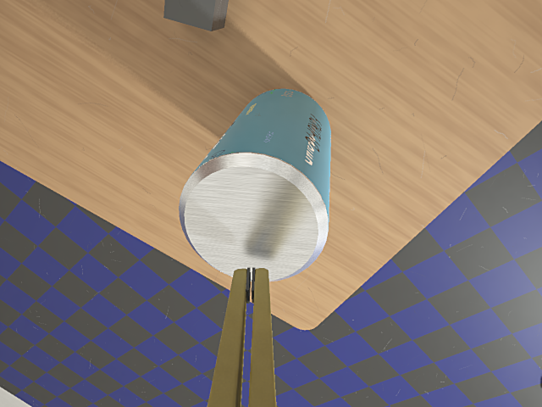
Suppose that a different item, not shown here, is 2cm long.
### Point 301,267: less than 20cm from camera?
Yes

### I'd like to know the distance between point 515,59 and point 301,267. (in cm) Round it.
About 18cm.

